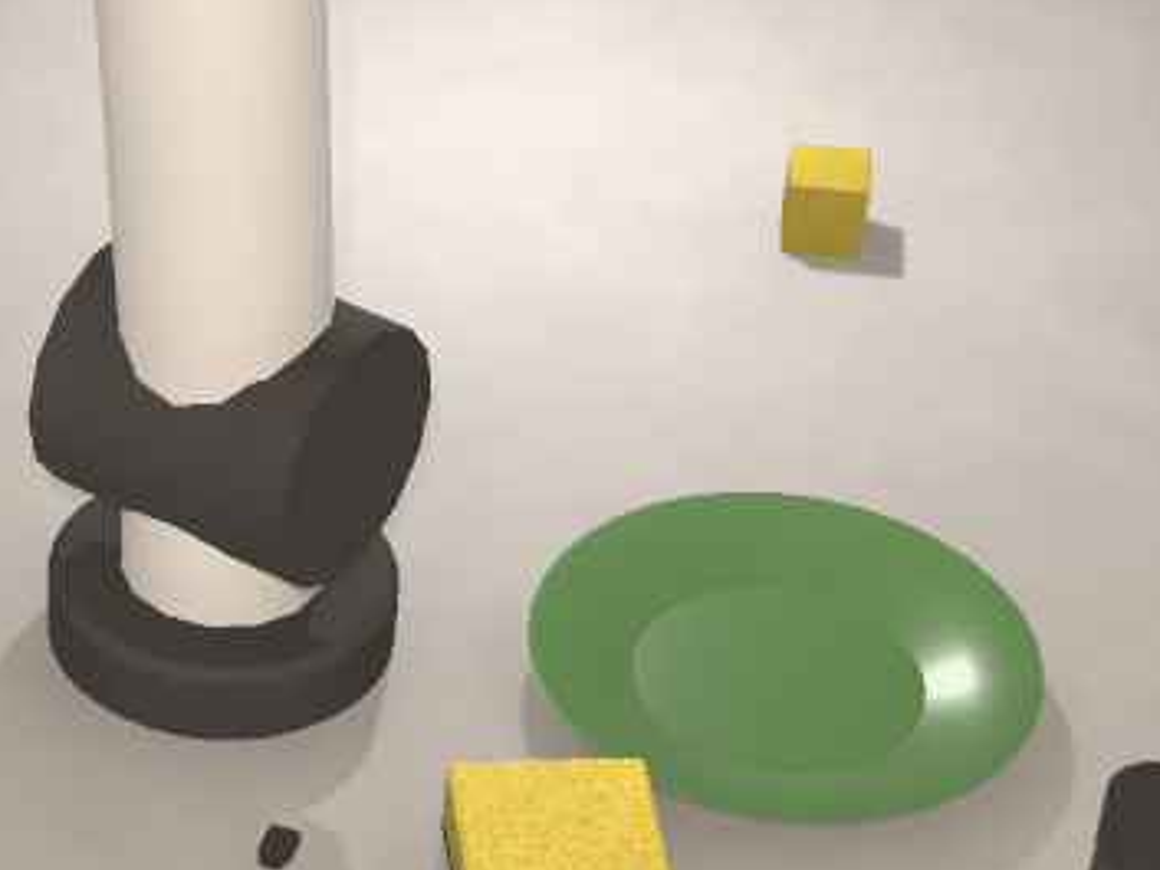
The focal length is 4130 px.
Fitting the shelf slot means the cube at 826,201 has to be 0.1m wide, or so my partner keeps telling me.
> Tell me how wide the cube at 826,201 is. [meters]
0.04m.
